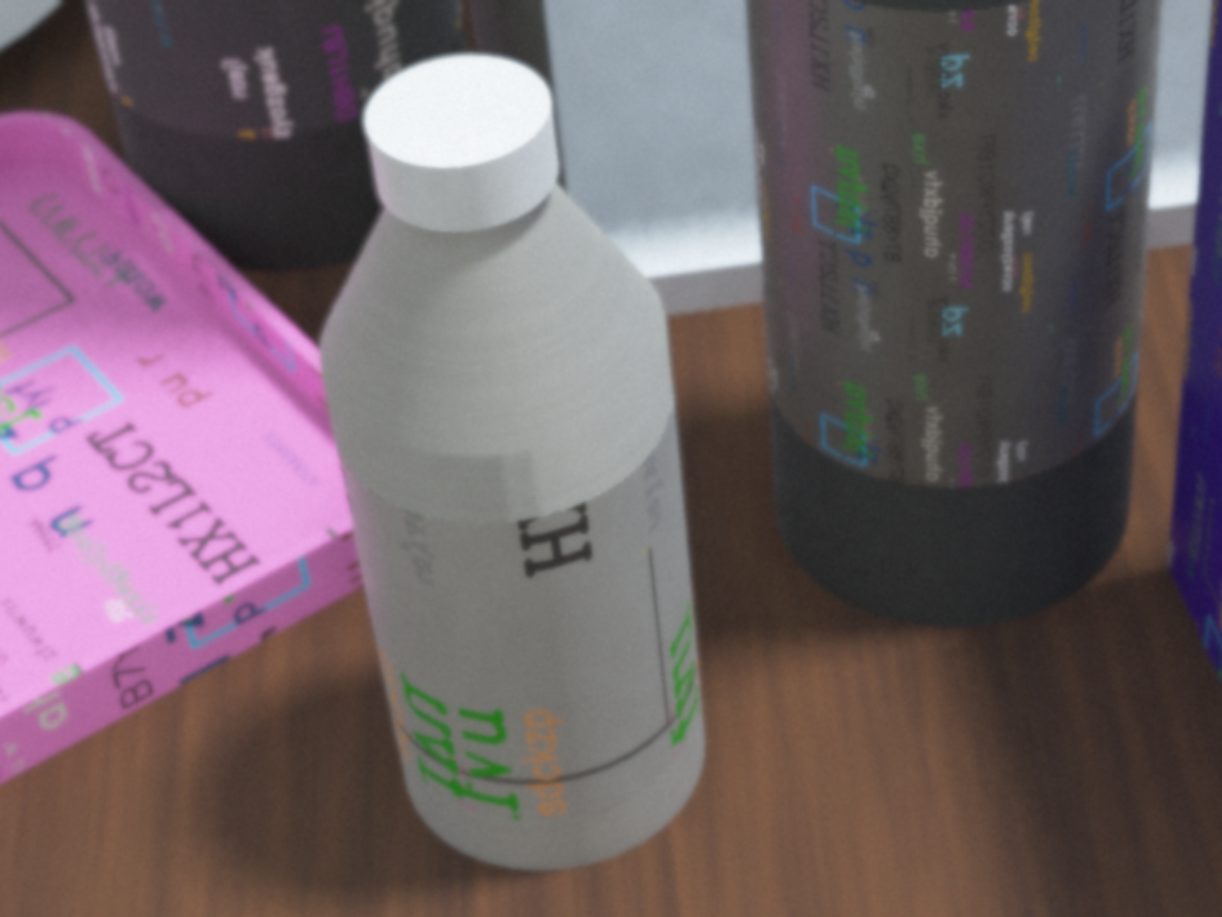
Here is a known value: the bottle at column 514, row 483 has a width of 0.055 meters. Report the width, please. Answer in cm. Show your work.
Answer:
Actual size: about 5.5 cm, as given
Answer: 5.5 cm
